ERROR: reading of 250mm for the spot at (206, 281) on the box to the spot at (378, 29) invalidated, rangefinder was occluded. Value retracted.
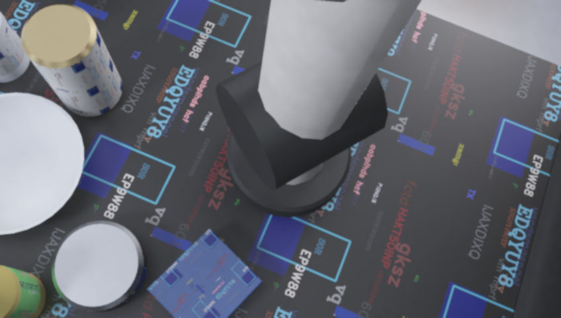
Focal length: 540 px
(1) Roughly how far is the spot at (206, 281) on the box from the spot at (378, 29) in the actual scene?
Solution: about 343mm
